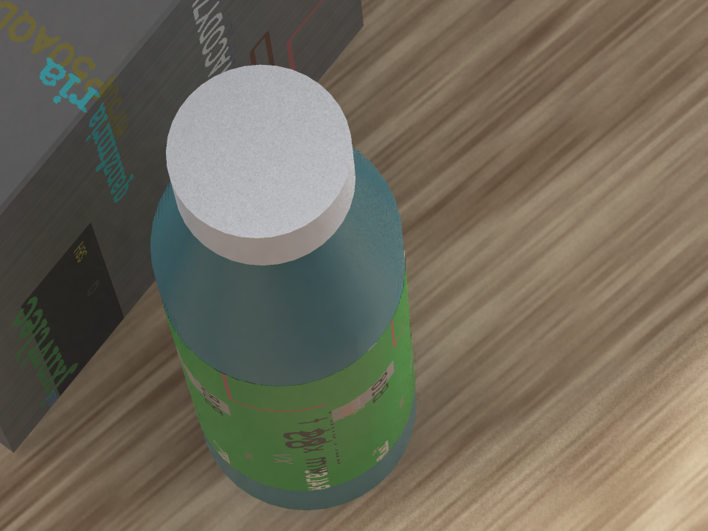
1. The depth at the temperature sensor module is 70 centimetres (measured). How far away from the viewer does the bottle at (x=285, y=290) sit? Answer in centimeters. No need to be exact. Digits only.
53
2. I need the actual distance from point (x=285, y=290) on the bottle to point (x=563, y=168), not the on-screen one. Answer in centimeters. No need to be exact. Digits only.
14
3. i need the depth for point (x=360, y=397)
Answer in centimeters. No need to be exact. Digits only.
58
